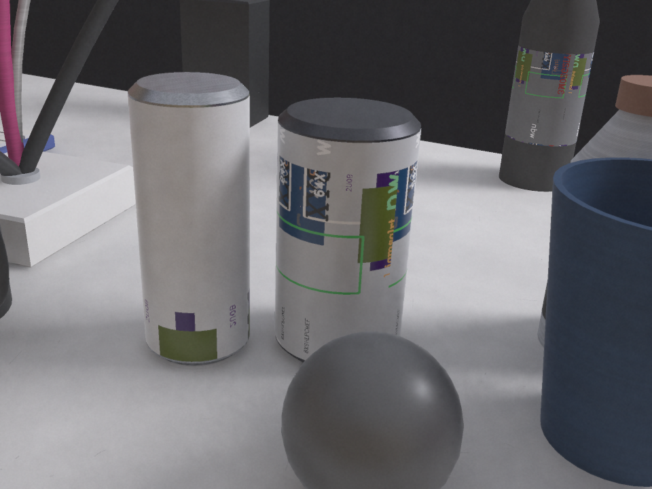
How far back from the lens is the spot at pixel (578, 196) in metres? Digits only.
0.301

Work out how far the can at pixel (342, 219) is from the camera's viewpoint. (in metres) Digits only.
0.312

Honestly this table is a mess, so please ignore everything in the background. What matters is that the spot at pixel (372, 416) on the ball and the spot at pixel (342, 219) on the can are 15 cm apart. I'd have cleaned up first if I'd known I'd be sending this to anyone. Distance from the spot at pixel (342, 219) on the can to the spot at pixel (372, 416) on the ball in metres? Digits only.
0.15

